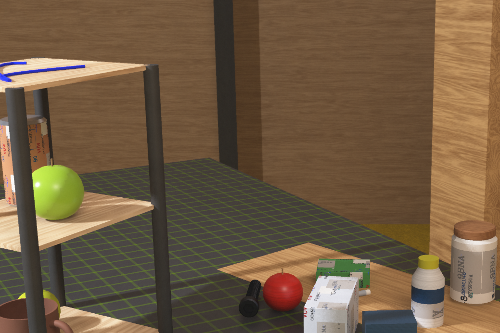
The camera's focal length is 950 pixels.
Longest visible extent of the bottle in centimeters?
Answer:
11 cm
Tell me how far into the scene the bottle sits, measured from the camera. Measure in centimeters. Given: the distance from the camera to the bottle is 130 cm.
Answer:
130 cm
